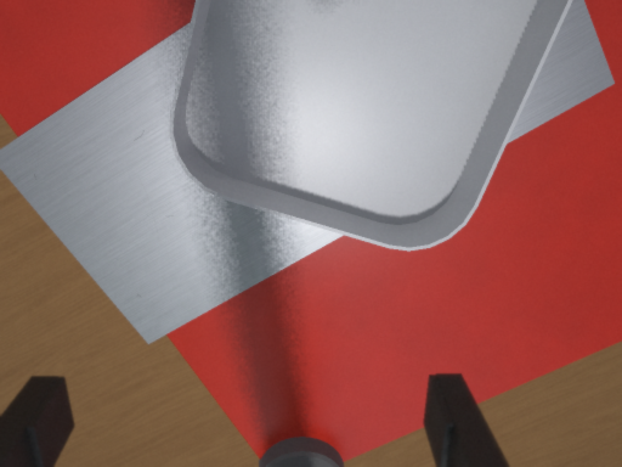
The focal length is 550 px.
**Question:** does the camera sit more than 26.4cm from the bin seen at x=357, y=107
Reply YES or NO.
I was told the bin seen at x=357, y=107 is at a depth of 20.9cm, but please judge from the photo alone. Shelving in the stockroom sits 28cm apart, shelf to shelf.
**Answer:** YES

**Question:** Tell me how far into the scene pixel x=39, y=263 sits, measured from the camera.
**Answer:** 147.2cm

